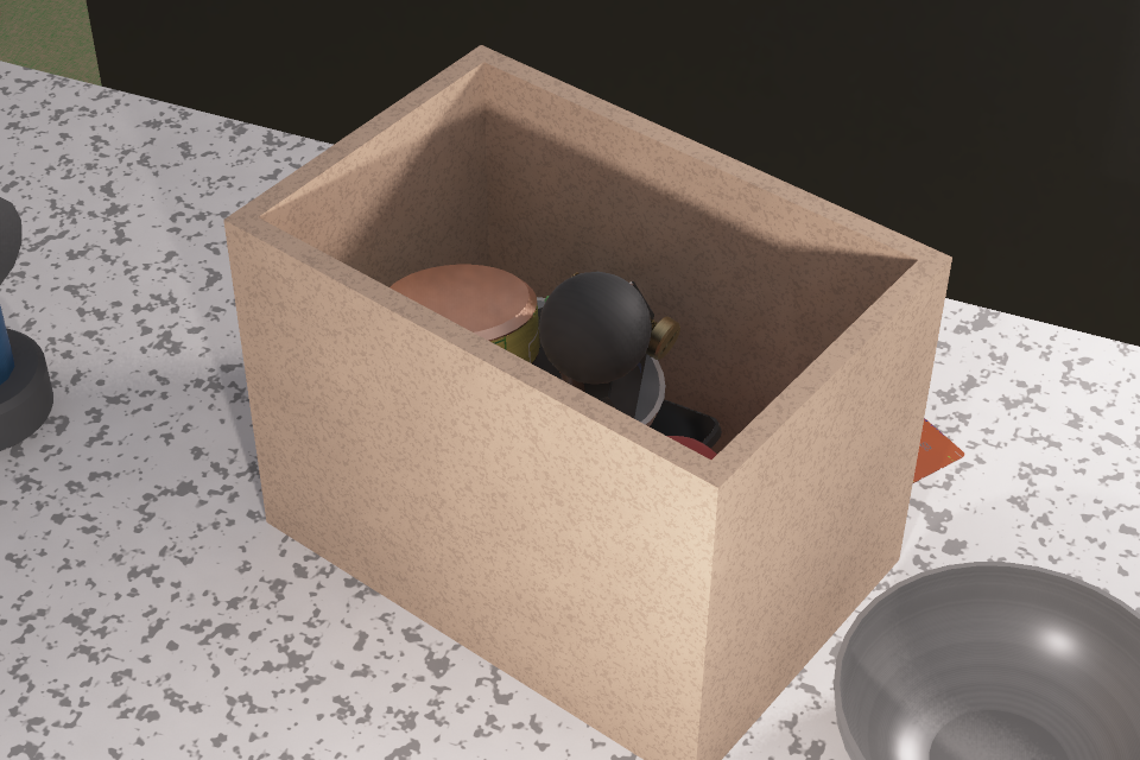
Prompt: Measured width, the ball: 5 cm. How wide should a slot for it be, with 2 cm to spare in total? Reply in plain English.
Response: That comes to 7 cm.

